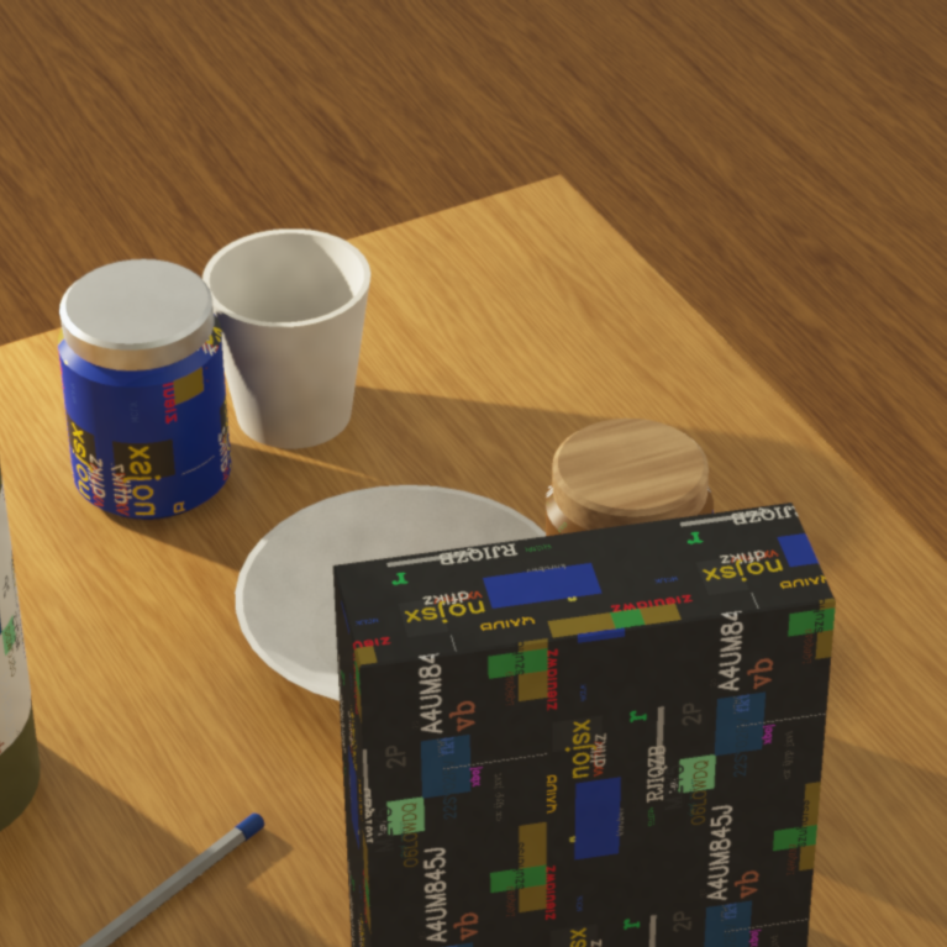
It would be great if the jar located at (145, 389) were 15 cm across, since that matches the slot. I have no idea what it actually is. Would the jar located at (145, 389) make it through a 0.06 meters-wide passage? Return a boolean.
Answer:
false
